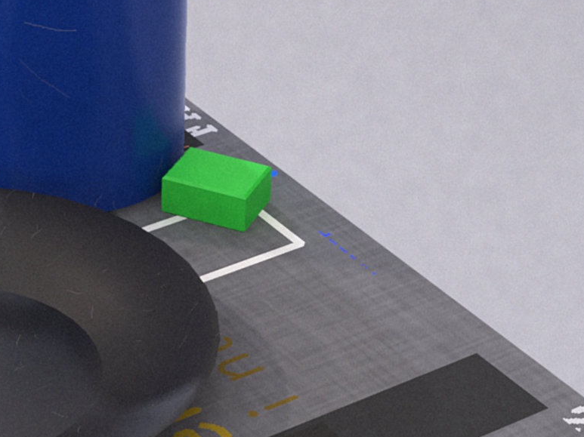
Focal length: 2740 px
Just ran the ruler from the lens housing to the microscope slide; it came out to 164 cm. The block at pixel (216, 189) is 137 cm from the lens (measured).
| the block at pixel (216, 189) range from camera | 137 cm |
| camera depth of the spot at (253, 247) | 137 cm |
